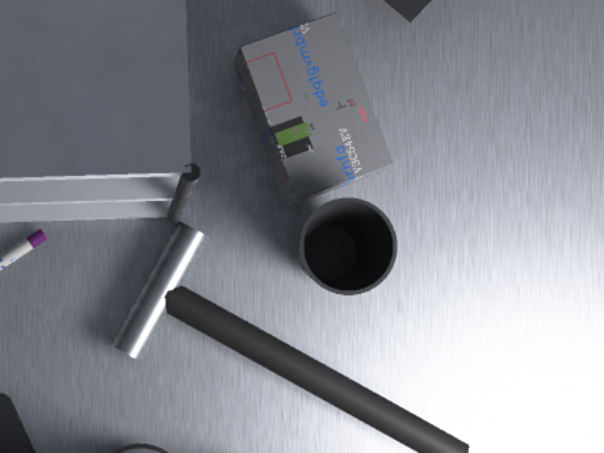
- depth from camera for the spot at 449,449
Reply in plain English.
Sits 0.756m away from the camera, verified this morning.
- 0.756m.
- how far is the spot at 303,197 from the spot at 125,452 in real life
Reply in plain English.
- It comes to 0.17m.
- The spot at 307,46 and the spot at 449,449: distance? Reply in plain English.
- Straight line: 0.238m.
